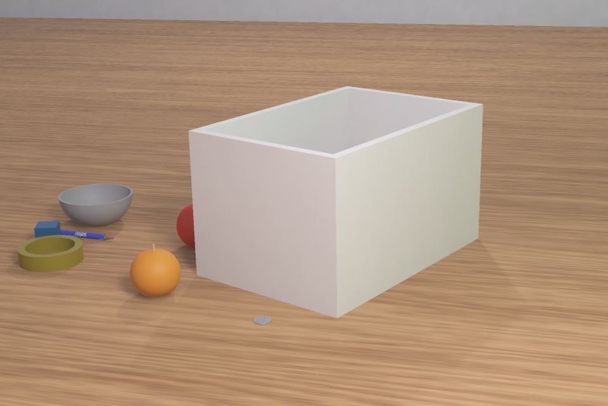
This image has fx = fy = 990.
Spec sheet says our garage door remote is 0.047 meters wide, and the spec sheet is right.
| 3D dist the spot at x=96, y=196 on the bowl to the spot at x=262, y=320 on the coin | 0.57 meters |
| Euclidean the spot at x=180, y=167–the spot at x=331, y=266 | 0.8 meters |
